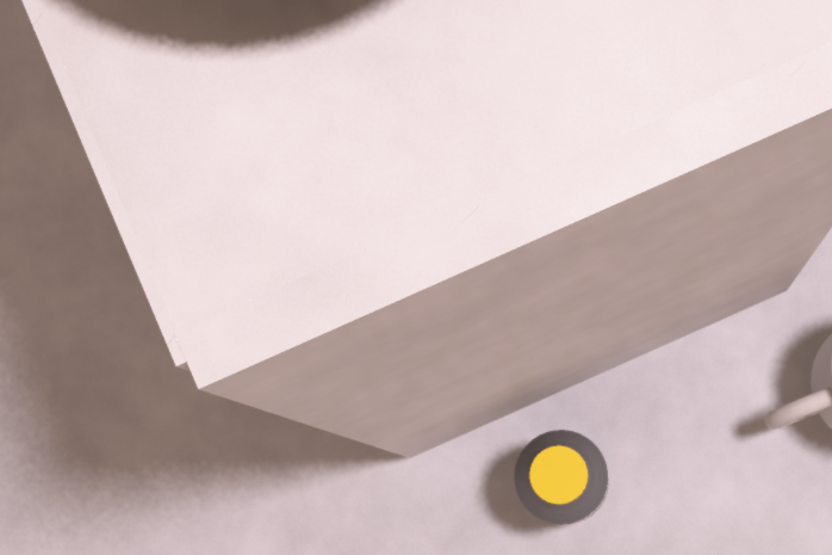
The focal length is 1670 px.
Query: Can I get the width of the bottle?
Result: roughly 0.05 metres
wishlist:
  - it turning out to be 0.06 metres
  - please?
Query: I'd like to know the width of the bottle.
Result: roughly 0.05 metres
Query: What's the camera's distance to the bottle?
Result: roughly 0.866 metres
